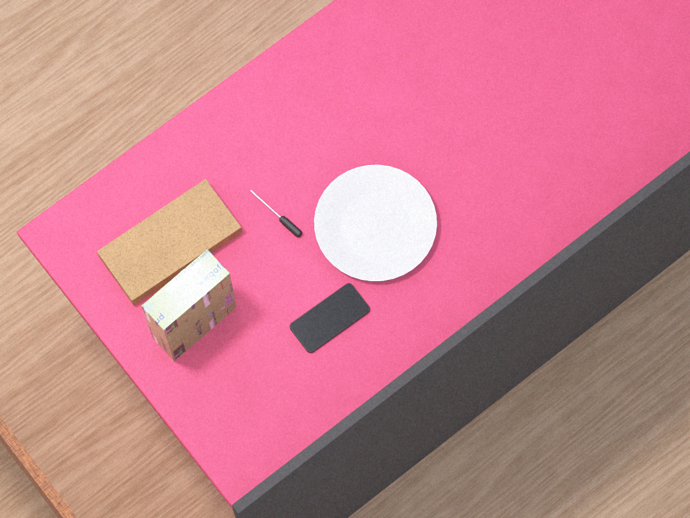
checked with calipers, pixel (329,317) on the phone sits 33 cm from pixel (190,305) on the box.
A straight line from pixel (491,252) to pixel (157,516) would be 103 cm long.
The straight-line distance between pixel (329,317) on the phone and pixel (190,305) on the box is 33 cm.
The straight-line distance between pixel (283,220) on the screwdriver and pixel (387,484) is 77 cm.
